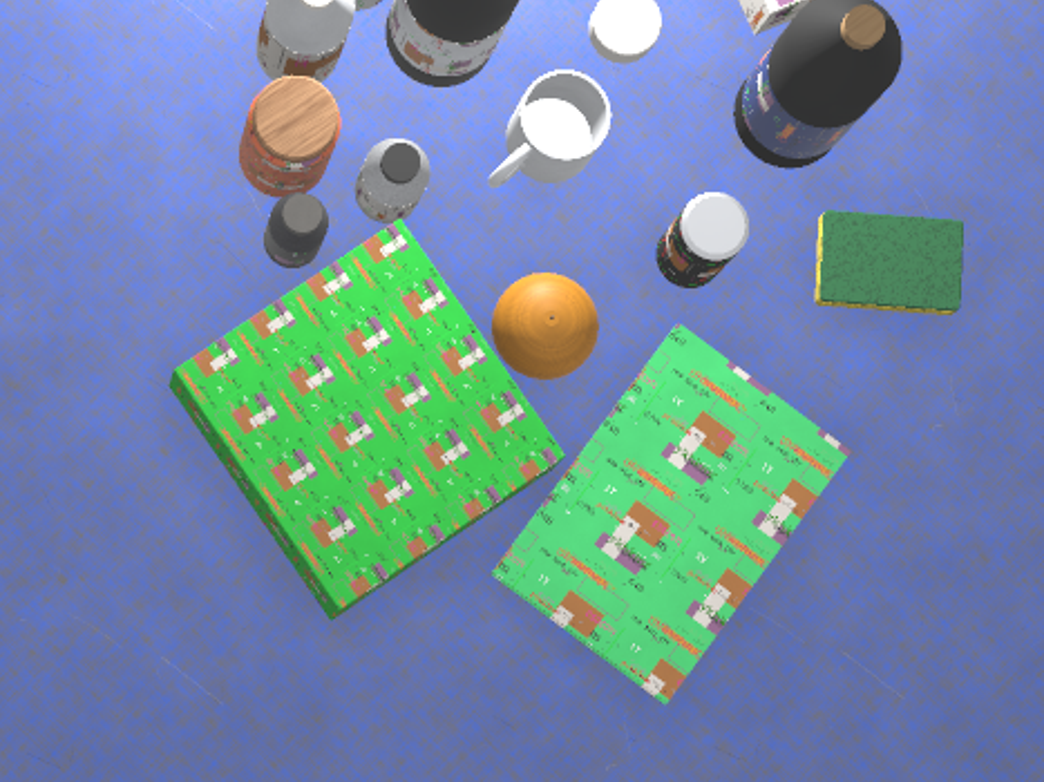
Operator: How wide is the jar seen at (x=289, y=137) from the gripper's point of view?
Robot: Approximately 0.07 m
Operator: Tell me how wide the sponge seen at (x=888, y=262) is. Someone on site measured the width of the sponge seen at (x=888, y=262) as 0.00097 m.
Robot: About 0.08 m, going by the photo. Is 0.00097 m a typo?
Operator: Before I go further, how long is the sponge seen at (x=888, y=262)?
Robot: Approximately 0.12 m
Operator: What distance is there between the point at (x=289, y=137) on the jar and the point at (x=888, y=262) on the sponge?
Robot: Approximately 0.5 m
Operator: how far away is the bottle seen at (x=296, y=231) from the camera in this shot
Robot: Approximately 3.38 m
